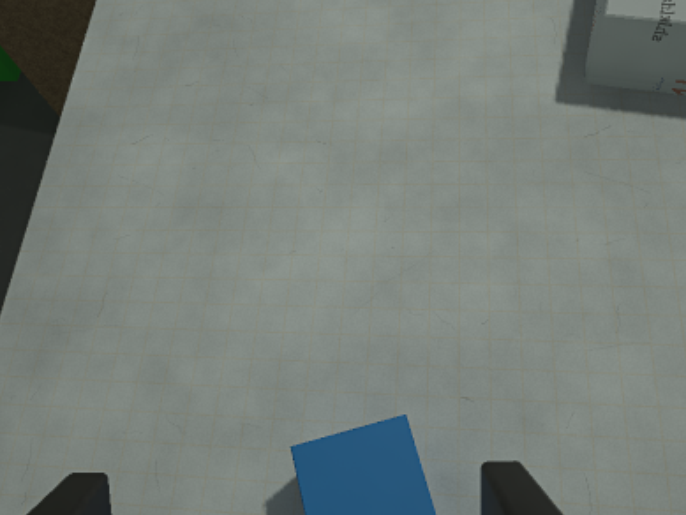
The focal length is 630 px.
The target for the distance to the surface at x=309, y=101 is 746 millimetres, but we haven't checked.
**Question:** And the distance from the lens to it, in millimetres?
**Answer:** 357 millimetres

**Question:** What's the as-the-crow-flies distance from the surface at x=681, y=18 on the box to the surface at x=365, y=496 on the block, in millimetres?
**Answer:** 250 millimetres

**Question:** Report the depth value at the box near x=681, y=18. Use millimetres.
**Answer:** 291 millimetres

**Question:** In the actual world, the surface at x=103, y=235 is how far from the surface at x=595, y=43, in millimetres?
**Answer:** 268 millimetres

